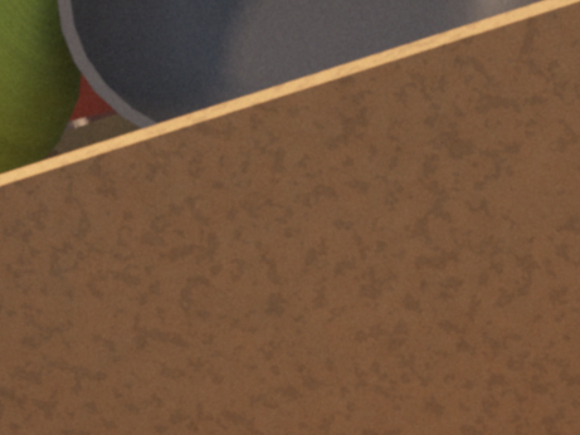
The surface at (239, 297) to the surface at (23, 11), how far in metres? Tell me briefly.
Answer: The 3D distance between the surface at (239, 297) and the surface at (23, 11) comes to 0.122 meters.
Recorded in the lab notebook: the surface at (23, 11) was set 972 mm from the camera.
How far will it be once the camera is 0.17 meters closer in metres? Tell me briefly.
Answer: It works out to 0.802 meters.
